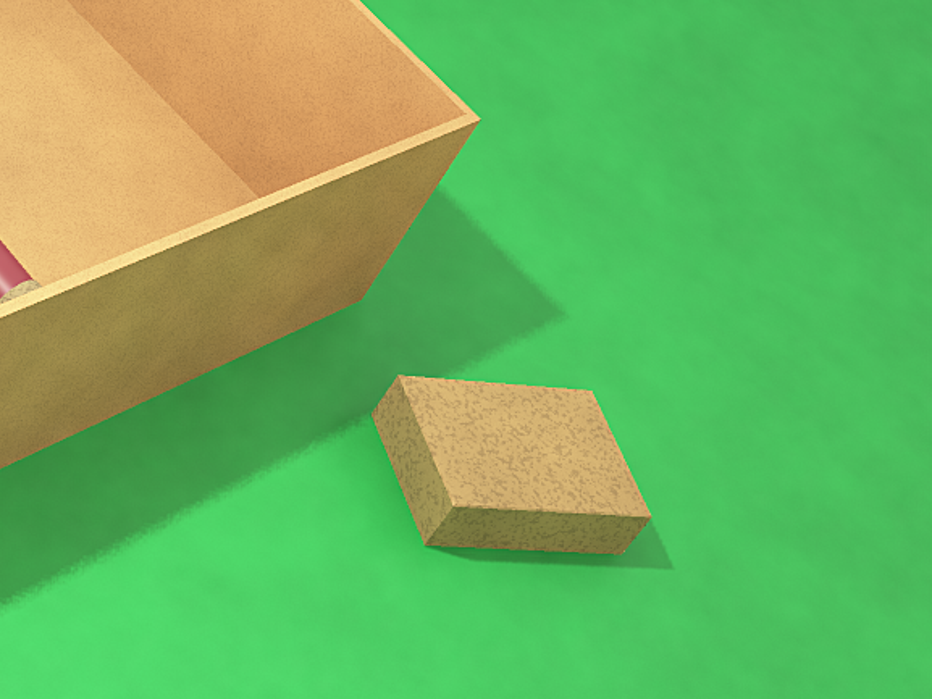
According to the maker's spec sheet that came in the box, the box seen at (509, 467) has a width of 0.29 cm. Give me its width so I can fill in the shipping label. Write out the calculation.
0.29 cm can't be right, so I'll go by the picture.
Distance from the camera ≈ 127.3 cm
Endpoints: (390, 458), (630, 474)
Size in the image = √((630 − 390)² + (474 − 458)²) = 241 px
Focal length ≈ 2860 px
Physical size = distance from the camera × size in the image / focal length = 127.3 × 241 / 2860 = 10.7 cm
